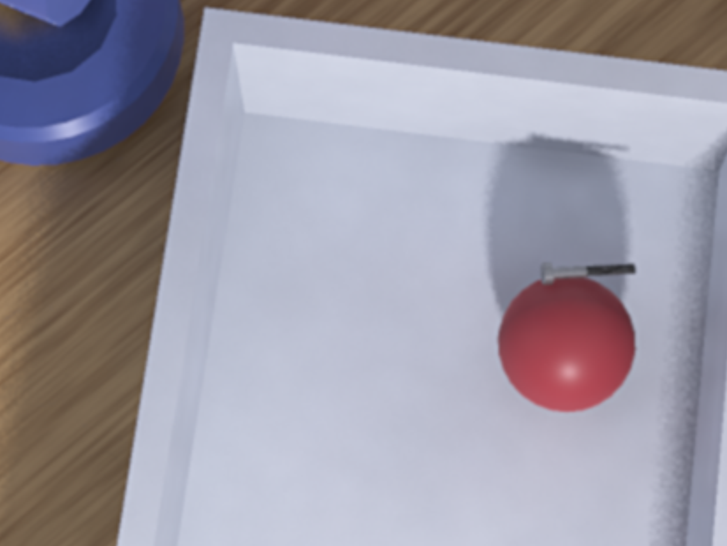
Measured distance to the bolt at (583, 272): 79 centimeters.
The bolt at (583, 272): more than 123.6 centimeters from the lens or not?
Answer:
Nope
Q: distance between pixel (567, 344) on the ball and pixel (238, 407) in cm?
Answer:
12.5 centimeters
